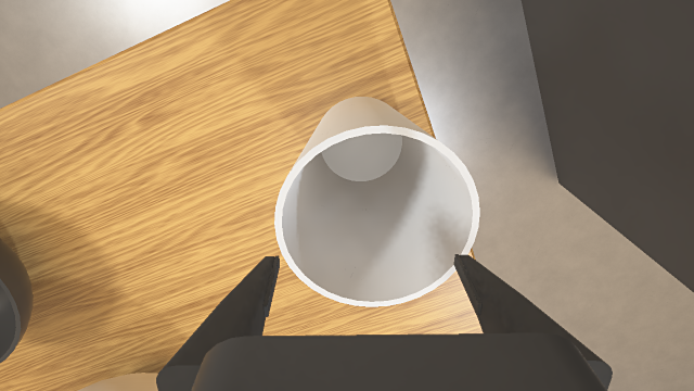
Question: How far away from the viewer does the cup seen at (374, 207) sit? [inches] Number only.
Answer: 10.2

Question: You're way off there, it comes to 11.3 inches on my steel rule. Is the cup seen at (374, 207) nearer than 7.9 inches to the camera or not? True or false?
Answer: false

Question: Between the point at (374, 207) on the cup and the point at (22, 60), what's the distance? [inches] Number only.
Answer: 42.2

